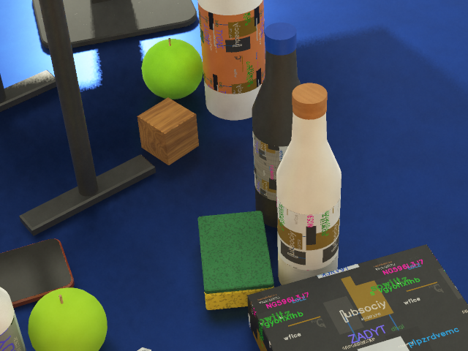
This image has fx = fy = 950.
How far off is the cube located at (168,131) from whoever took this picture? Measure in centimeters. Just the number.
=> 107.7
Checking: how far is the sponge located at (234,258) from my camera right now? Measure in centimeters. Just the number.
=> 94.9
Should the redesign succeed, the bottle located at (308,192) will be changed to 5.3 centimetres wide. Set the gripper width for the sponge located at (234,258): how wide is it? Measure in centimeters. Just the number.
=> 6.7
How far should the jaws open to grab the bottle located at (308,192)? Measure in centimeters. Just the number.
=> 5.8
